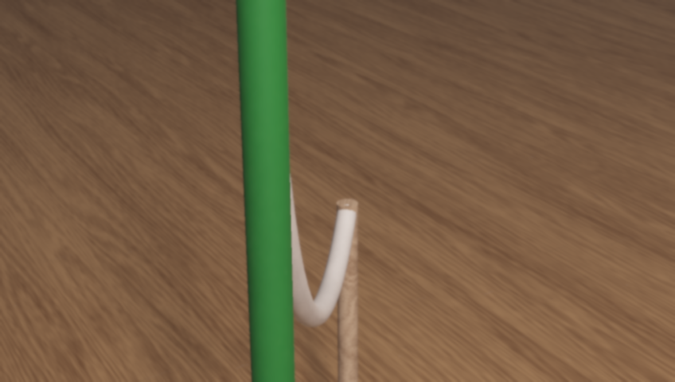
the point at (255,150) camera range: 45 centimeters
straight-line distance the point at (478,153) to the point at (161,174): 36 centimeters
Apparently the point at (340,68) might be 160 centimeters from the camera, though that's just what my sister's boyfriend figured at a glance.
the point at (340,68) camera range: 162 centimeters
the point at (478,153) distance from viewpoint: 131 centimeters
